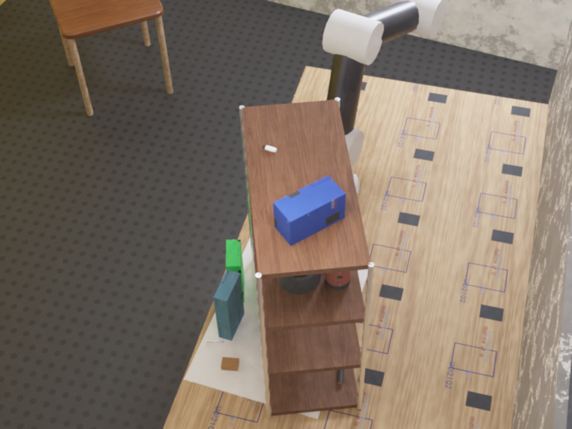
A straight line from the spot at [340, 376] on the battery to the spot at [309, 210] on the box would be 61 centimeters long.
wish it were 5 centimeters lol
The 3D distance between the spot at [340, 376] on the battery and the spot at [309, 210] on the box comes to 61 centimeters.
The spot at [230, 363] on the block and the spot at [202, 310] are 115 centimeters apart.
